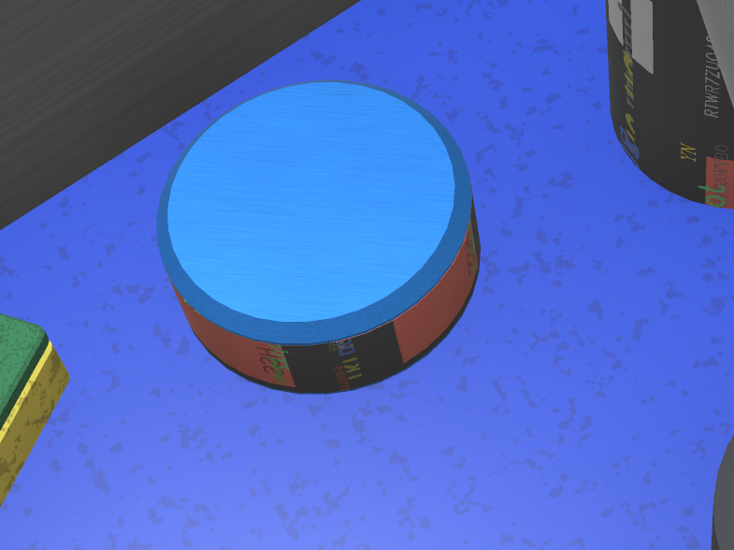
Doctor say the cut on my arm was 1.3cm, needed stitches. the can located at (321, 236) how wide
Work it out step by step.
Depth: about 47.5 cm
Endpoints: (163, 262), (475, 212)
Size in pixels = sqrt((475 - 163)^2 + (262 - 212)^2) = 316 px
Focal length: about 1810 px
Physical size = depth * size in pixels / focal length = 47.5 * 316 / 1810 = 8.3 cm
